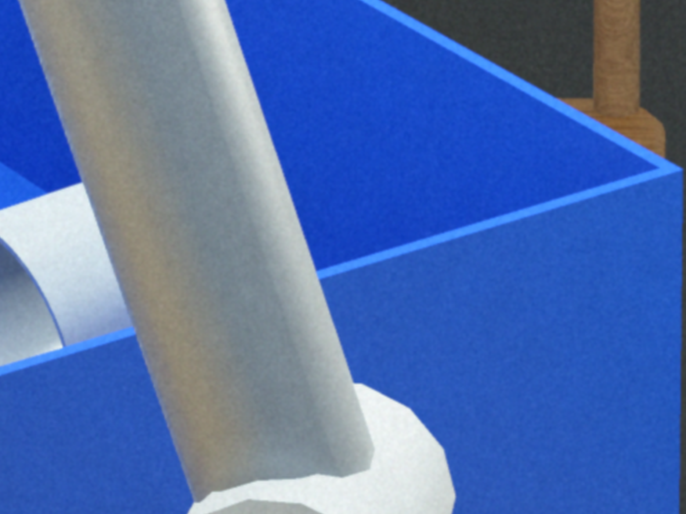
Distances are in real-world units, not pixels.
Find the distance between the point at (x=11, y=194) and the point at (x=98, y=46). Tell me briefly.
Around 77 cm.
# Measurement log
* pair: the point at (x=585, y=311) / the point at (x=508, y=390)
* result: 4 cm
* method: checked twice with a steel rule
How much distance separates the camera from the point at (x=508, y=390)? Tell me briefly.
The depth is 203 cm.
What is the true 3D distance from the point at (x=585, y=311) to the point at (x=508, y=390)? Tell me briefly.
You said it's 4 cm.
